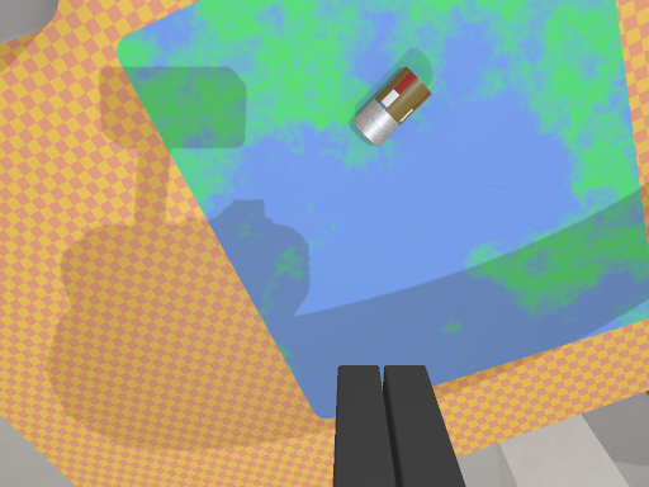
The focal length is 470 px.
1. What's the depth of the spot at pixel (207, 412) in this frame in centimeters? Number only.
46
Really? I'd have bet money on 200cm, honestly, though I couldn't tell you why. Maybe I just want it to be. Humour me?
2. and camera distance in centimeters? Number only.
46
